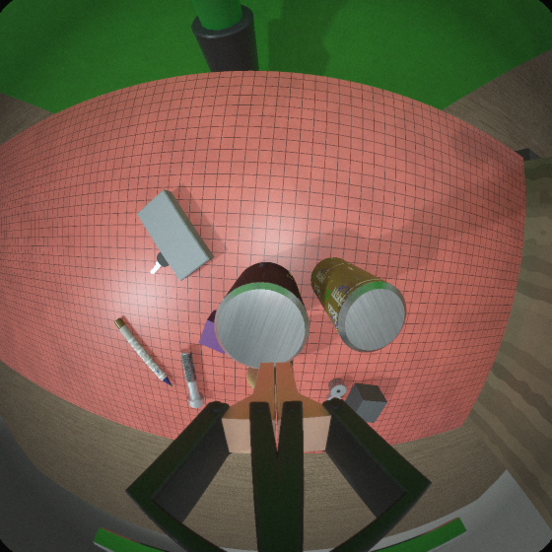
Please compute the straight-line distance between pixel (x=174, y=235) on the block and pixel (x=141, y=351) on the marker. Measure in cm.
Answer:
17.8 cm
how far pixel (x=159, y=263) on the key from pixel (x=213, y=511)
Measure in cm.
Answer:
266.4 cm
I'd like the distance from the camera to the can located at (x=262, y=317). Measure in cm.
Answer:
17.2 cm
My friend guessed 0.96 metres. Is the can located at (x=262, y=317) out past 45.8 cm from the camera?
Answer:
Nope
